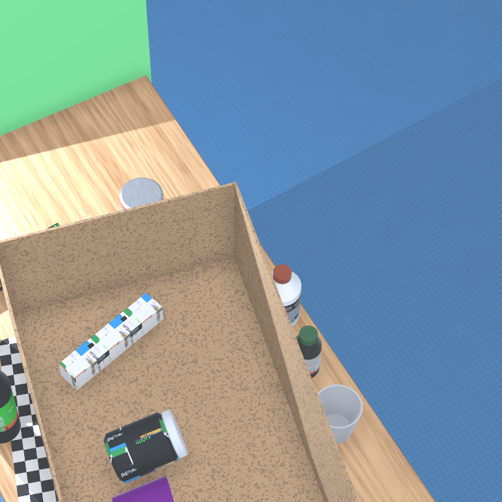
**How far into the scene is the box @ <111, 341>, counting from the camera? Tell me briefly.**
I'd say 2.38 meters.

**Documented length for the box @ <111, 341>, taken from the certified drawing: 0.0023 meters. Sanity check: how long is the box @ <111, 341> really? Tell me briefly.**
Roughly 0.2 meters. The 0.0023 meters figure must have the wrong number or unit.

